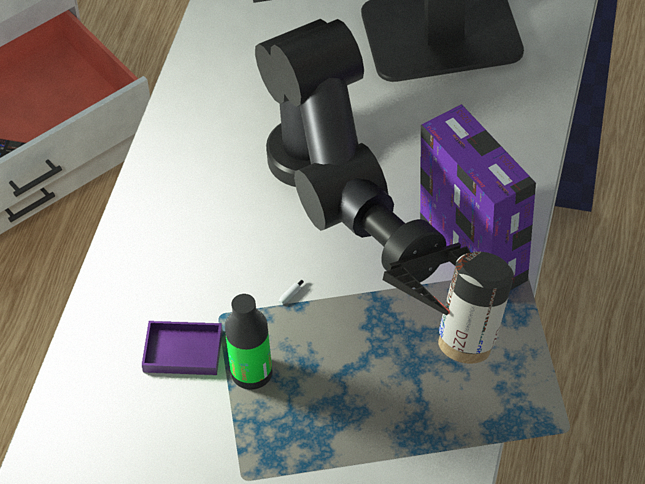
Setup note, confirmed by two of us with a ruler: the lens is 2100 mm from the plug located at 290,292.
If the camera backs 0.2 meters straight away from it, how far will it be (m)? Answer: 2.3 meters
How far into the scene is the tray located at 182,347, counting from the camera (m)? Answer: 2.07 meters
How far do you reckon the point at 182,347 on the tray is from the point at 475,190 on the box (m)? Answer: 0.38 meters
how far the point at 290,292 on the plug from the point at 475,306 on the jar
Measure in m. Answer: 0.31 meters
